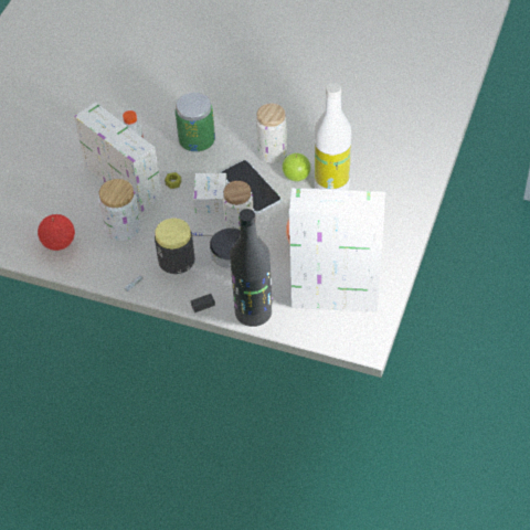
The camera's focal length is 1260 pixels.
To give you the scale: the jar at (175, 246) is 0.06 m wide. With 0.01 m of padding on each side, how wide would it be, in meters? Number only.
0.08
